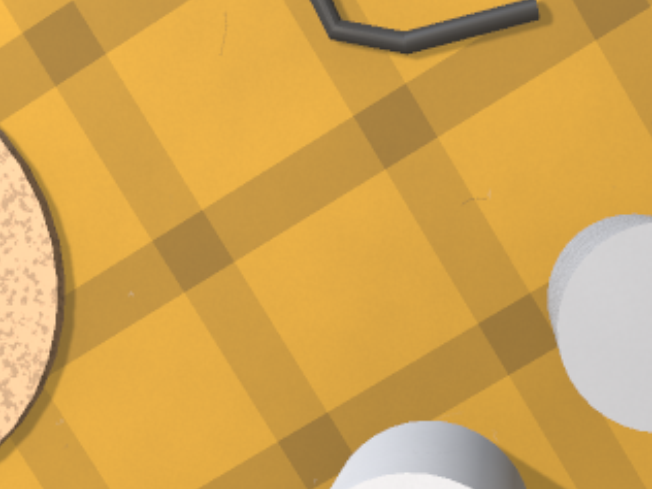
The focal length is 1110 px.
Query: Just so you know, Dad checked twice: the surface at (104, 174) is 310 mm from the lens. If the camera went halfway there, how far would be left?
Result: It works out to 155 mm.
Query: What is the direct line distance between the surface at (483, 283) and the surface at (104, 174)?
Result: A straight line from the surface at (483, 283) to the surface at (104, 174) would be 106 mm long.
